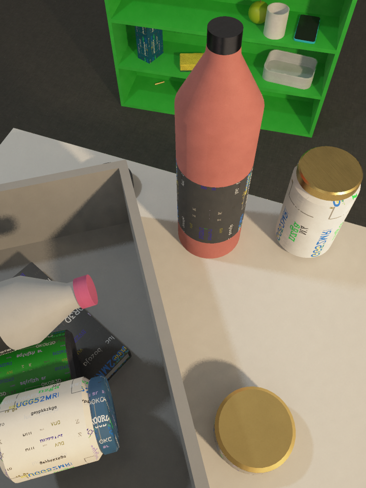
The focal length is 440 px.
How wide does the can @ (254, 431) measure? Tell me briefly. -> I'd say 3.4 inches.
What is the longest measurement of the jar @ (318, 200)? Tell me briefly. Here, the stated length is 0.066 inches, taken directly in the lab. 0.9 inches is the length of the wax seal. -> About 6 inches, going by the photo. Is 0.066 inches a typo?
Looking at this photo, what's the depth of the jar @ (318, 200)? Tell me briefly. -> 19.8 inches from the camera.
